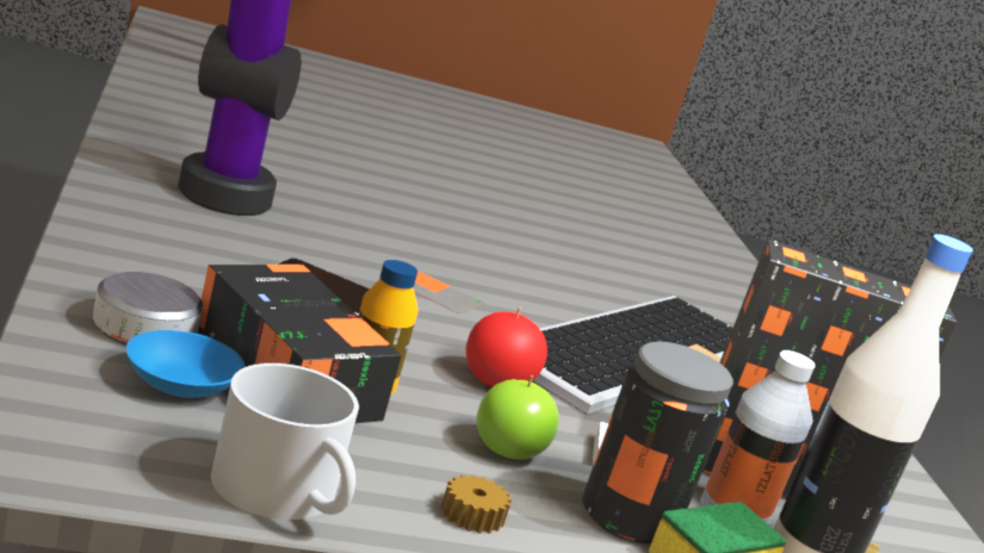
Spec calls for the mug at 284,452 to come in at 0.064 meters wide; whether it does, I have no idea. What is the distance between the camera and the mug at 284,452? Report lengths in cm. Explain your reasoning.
Physical size ~ 9.4 cm
Edge pixels: (221, 429), (347, 454)
Apparent size = sqrt((347 - 221)**2 + (454 - 429)**2) = 128 px
Focal length ~ 1330 px
Distance from the camera = focal length * physical size / apparent size = 1330 * 9.4 / 128 = 97.7 cm
